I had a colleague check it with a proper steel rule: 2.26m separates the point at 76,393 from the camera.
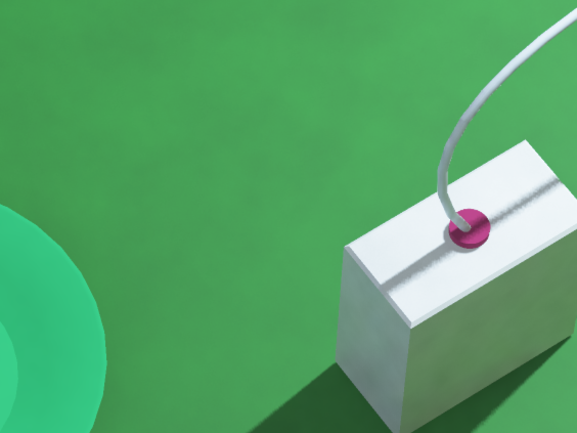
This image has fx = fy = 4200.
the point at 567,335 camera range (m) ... 2.3
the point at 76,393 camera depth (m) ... 2.26
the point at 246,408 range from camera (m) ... 2.28
